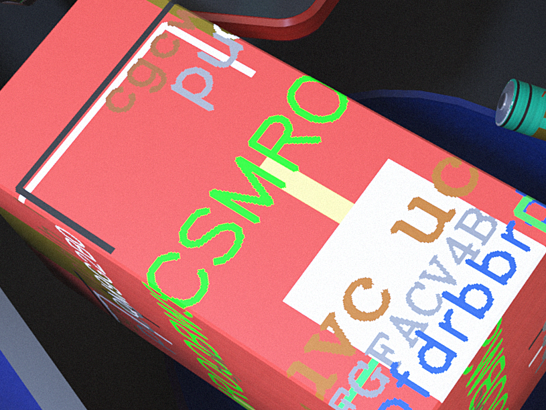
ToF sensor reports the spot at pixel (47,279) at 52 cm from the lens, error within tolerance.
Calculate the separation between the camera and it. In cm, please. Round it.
52 cm

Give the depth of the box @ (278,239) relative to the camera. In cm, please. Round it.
about 32 cm

